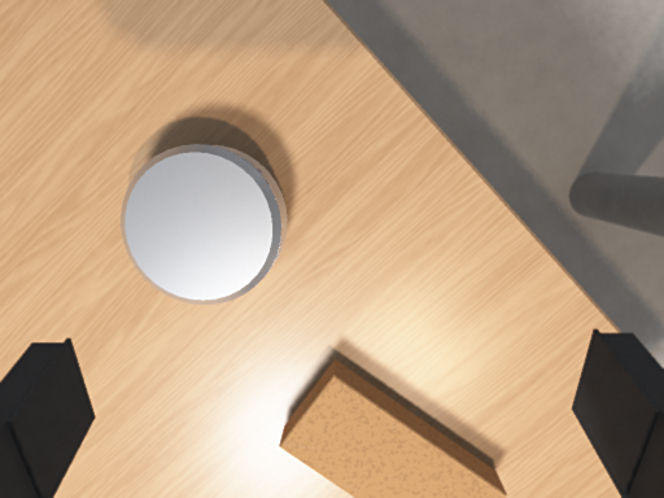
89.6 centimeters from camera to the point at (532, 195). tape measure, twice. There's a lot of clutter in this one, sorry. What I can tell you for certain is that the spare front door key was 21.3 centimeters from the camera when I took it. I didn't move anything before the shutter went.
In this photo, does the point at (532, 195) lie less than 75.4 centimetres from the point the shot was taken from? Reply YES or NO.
NO
